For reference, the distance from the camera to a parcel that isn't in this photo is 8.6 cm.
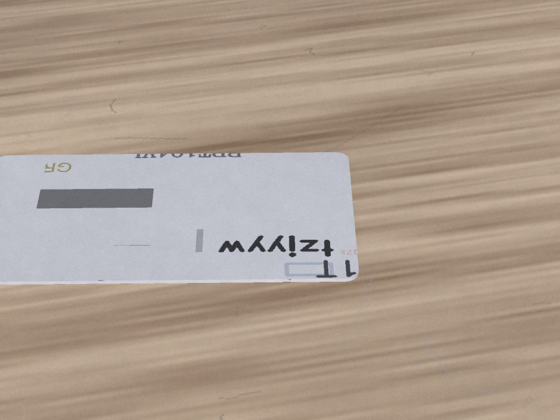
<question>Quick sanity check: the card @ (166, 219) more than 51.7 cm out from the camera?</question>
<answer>No</answer>
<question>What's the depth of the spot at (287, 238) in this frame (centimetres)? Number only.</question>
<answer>37</answer>
